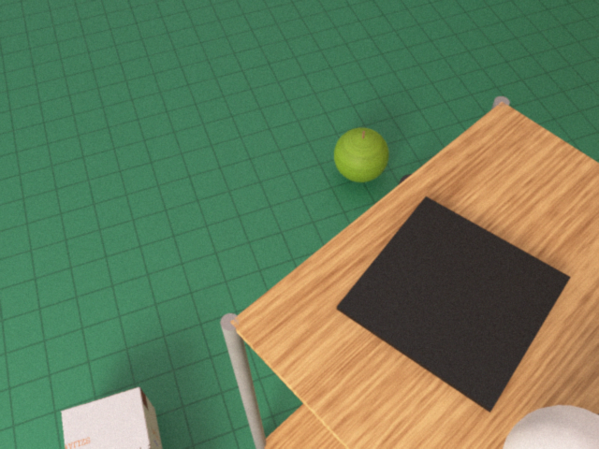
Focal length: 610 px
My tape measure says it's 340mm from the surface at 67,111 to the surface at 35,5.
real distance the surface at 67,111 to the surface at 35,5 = 340mm
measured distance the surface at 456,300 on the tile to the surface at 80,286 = 629mm
